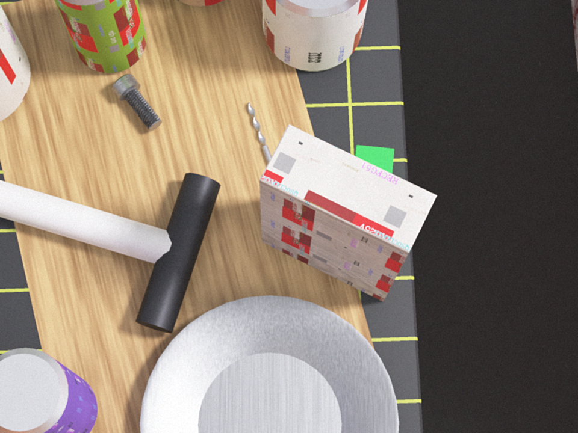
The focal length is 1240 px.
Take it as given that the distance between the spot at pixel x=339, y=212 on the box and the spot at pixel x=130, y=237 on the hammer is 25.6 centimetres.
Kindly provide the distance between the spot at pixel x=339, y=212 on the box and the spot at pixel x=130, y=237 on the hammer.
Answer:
25.6 centimetres
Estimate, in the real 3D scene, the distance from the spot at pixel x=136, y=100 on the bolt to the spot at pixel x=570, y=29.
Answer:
Approximately 134.3 centimetres
